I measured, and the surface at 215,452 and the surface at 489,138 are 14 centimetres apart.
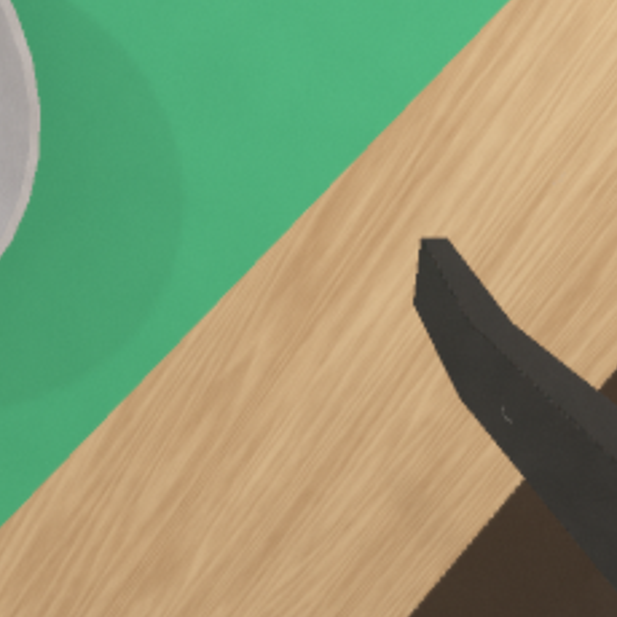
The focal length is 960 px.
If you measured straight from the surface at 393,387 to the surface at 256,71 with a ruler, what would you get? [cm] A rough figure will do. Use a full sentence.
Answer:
The direct distance between the surface at 393,387 and the surface at 256,71 works out to 12 centimetres.
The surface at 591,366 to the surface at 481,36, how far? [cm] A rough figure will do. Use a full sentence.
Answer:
A straight line from the surface at 591,366 to the surface at 481,36 would be 12 centimetres long.
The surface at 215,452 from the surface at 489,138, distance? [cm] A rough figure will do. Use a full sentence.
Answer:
The straight-line distance between the surface at 215,452 and the surface at 489,138 is 14 centimetres.
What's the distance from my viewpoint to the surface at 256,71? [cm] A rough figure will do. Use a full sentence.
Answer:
The surface at 256,71 has a depth from the camera of 27 centimetres.
